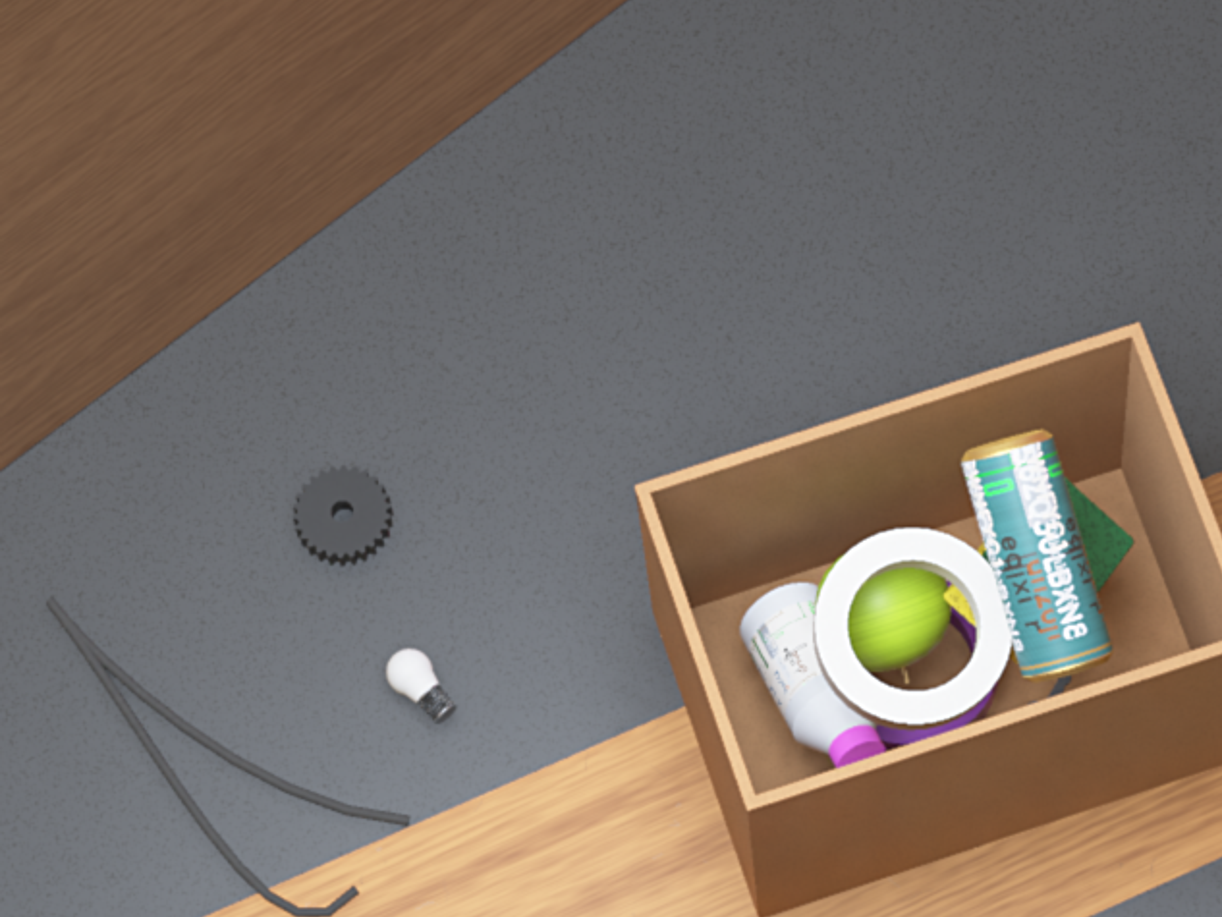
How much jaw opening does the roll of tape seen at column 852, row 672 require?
My estimate is 11cm.
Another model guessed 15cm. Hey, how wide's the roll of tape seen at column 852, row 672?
That'd be about 11cm.
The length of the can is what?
Looks like 14cm.
